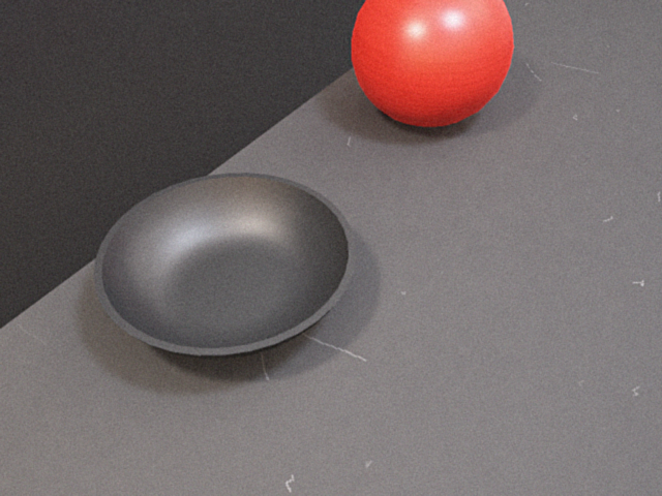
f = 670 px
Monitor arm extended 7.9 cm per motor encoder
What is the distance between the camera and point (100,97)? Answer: 44.6 cm
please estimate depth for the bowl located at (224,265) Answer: 28.6 cm
